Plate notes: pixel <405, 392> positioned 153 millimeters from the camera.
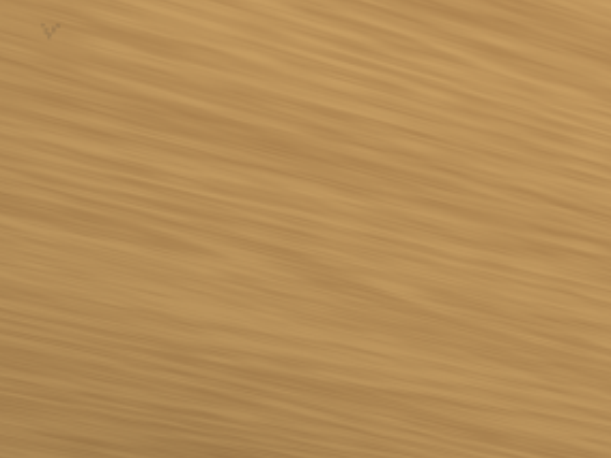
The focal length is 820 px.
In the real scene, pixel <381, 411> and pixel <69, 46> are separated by 86 millimeters, point to point.
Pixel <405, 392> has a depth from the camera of 153 millimeters.
